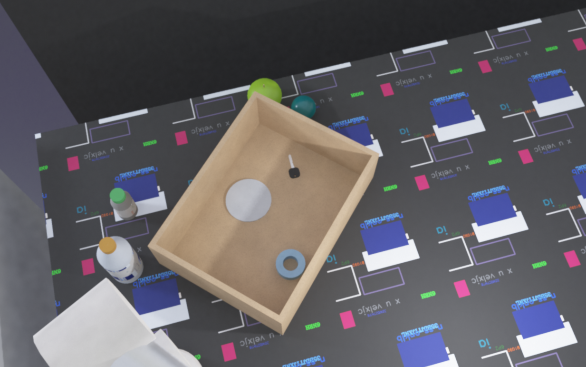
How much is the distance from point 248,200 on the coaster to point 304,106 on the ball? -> Approximately 246 millimeters
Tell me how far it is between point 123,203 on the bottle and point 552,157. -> Approximately 949 millimeters
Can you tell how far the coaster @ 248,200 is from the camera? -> Approximately 1403 millimeters
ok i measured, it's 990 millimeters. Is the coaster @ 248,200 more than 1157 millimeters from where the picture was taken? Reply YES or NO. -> NO
